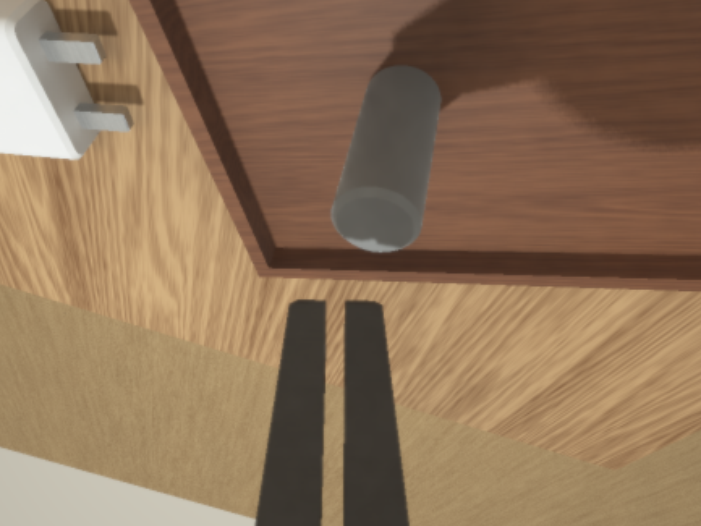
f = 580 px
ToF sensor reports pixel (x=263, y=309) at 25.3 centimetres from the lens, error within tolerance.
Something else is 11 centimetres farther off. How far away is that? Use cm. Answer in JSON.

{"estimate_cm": 36.3}

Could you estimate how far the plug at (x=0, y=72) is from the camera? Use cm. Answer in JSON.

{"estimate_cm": 15.2}

